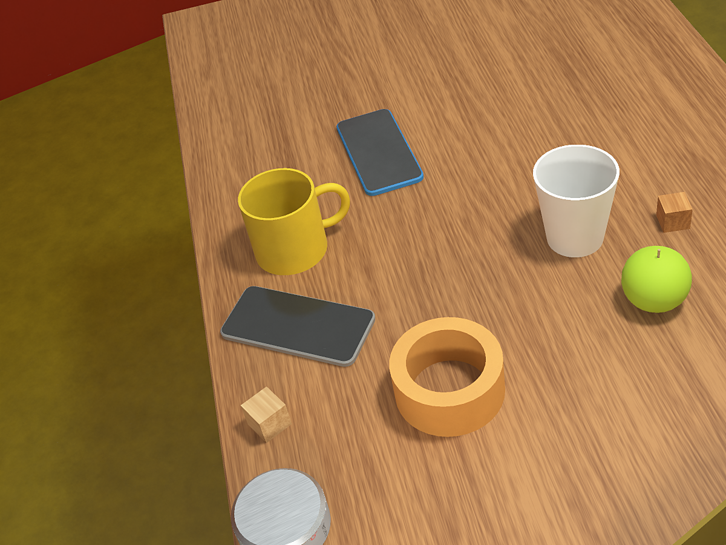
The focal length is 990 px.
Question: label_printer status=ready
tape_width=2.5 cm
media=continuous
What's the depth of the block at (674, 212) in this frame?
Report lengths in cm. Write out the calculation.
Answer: Physical span: about 3.8 cm
Edges: (656, 214), (692, 209)
Apparent span = sqrt((692 - 656)^2 + (214 - 209)^2) = 36 px
Depth = focal length * physical span / apparent span = 990 * 3.8 / 36 = 104.5 cm
